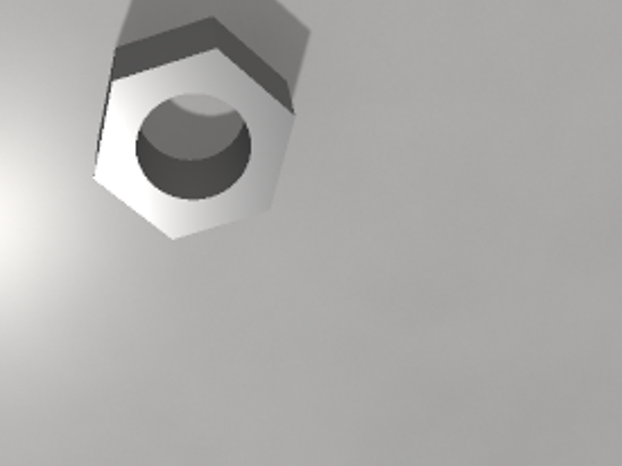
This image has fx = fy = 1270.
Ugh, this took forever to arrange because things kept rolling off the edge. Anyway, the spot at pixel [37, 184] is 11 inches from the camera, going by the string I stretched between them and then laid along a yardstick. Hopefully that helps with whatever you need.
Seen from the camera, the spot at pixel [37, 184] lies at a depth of 11 inches.
